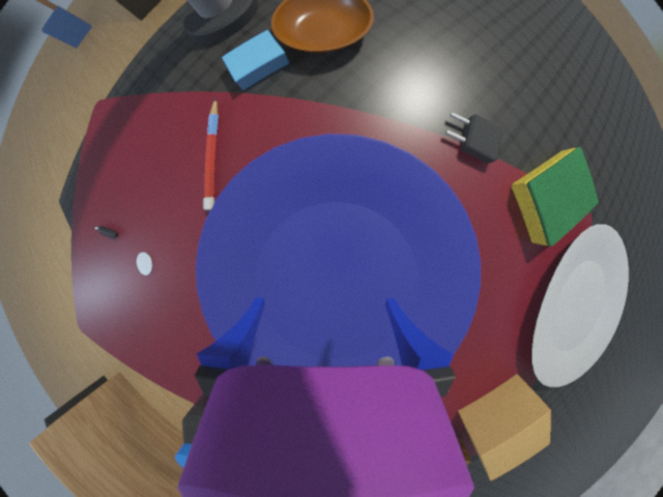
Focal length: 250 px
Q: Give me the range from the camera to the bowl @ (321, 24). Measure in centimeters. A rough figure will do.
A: 18
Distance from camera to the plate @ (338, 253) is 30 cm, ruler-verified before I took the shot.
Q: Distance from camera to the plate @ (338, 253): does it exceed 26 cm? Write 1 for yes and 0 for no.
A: 1
